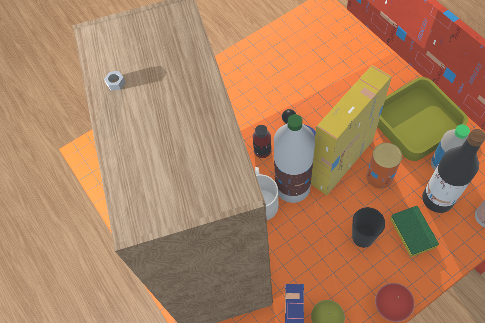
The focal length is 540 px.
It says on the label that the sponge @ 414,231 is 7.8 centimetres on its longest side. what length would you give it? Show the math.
True size = 7.8 cm (as stated)
No estimate is needed, so the answer is 7.8 cm.
